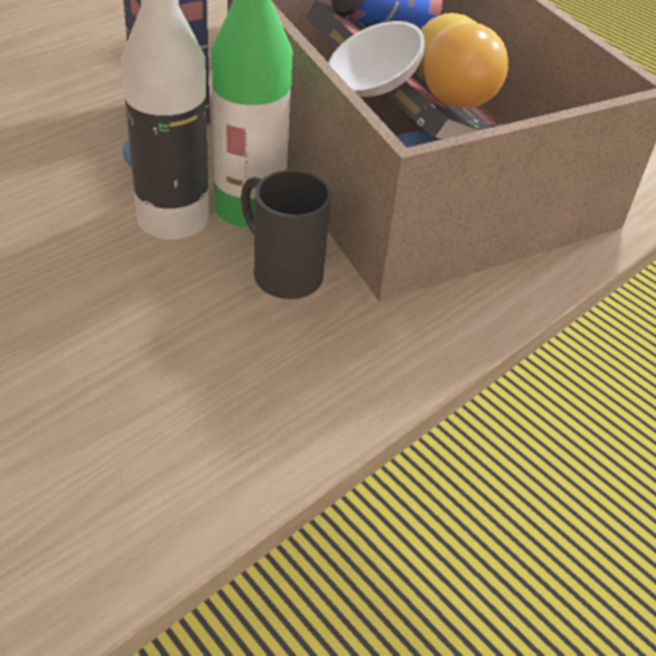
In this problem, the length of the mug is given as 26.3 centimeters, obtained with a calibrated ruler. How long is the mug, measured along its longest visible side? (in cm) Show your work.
Actual size = 26.3 cm (your figure)
So the length is 26.3 cm.
